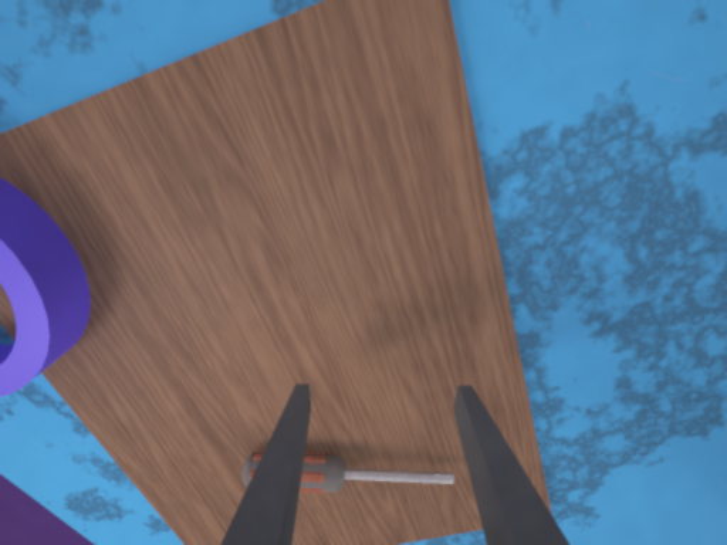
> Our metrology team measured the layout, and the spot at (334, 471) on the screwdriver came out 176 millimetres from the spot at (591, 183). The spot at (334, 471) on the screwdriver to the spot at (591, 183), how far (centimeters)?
From what you told me, 17.6 centimetres.
